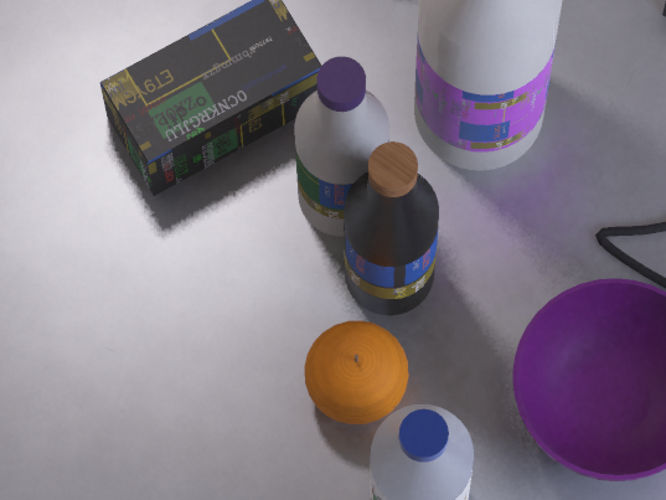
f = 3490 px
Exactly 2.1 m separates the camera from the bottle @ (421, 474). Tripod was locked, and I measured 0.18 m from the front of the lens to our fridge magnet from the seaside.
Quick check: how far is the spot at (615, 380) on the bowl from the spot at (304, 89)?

Approximately 0.28 m.

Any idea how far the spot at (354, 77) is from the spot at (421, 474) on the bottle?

Approximately 0.24 m.

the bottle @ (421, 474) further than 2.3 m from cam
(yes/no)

No.

